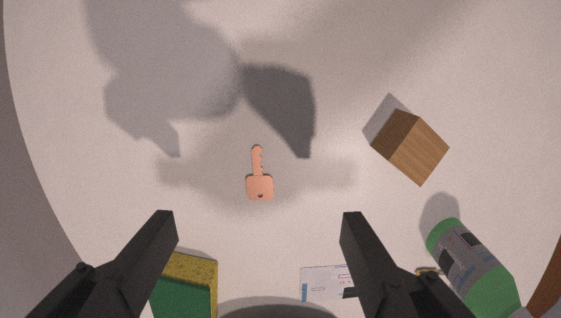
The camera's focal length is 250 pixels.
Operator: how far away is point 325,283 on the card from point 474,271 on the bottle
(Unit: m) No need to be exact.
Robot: Approx. 0.14 metres
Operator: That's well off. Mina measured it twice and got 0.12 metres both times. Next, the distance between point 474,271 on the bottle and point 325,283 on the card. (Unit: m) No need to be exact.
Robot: 0.12 metres
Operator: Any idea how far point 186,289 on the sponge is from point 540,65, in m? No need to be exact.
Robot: Approx. 0.35 metres
